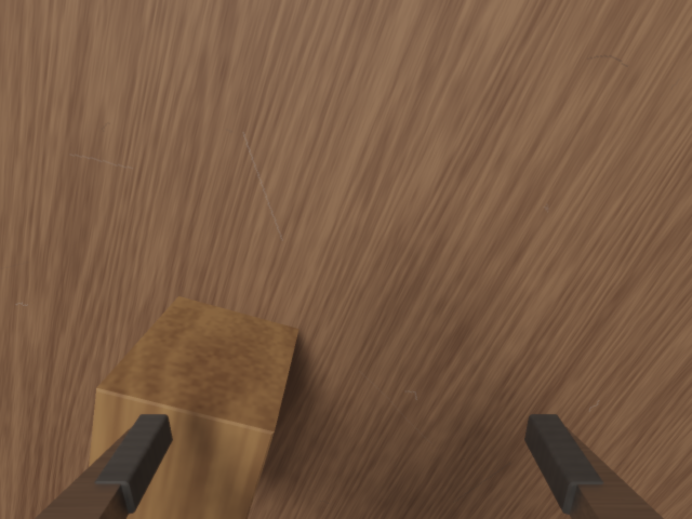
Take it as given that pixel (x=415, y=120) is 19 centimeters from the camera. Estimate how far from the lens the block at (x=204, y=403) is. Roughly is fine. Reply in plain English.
The camera is 16 centimeters from the block at (x=204, y=403).
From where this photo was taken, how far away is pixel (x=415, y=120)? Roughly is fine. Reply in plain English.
It's 19 centimeters away.
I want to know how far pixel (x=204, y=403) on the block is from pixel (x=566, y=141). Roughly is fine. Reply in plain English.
It comes to 20 centimeters.
